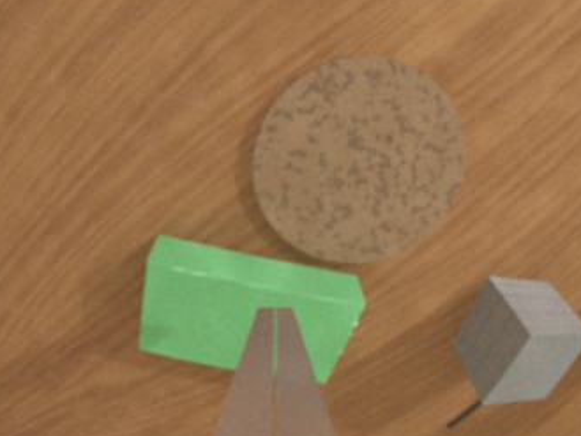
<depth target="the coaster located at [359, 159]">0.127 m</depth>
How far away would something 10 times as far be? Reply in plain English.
It works out to 1.27 m.
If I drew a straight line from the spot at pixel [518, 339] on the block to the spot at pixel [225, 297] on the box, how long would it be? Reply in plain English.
It comes to 0.107 m.
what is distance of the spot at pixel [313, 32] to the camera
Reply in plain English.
The camera is 0.111 m from the spot at pixel [313, 32].
